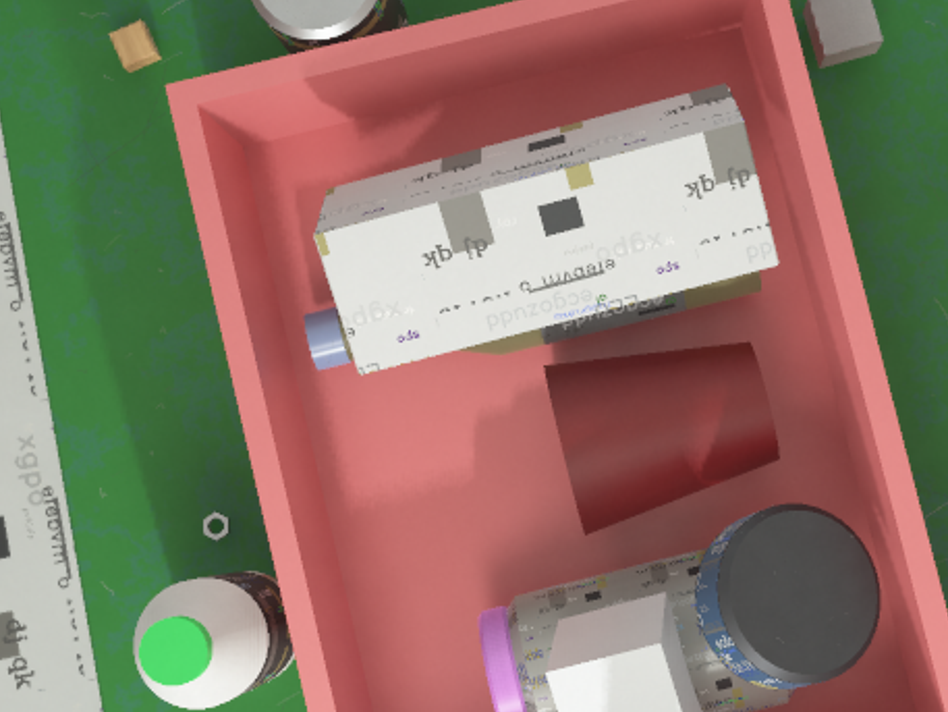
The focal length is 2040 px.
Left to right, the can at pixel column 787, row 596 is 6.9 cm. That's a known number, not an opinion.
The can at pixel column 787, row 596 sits 75.5 cm from the camera.
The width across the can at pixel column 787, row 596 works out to 6.9 cm.
